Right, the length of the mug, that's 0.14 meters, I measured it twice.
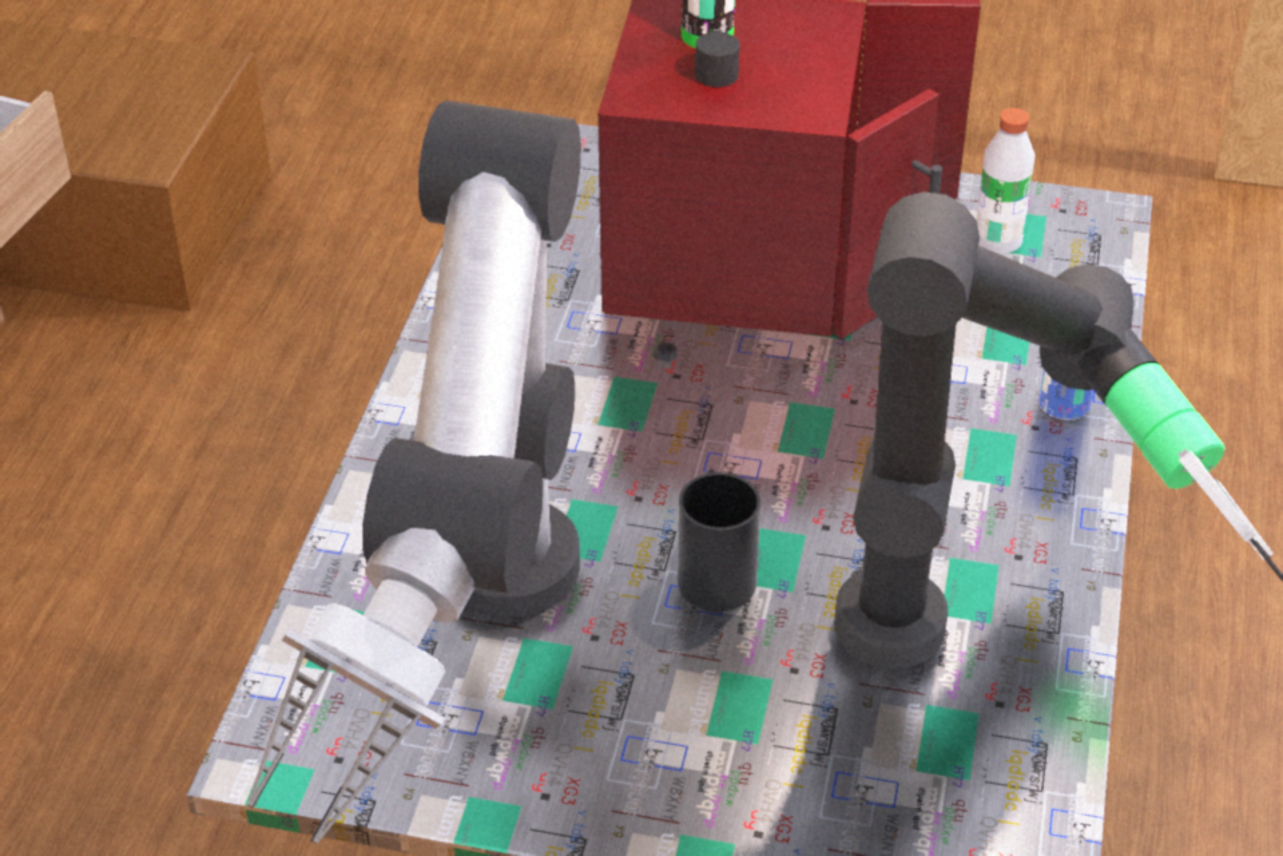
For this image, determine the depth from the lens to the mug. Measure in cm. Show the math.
Actual span ≈ 14.0 cm (your figure)
Edges: (716, 610), (720, 473)
Span in pixels = √((720 - 716)² + (610 - 473)²) = 137 px
Focal length ≈ 2170 px
Depth = focal length · actual span / span in pixels = 2170 · 14.0 / 137 = 221.8 cm
